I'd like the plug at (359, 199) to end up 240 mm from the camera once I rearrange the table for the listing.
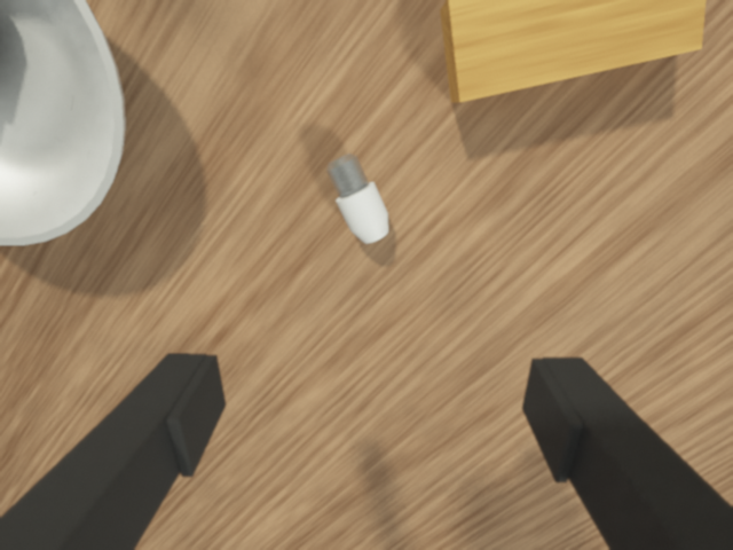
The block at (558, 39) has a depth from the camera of 131 mm.
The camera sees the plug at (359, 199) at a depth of 154 mm.
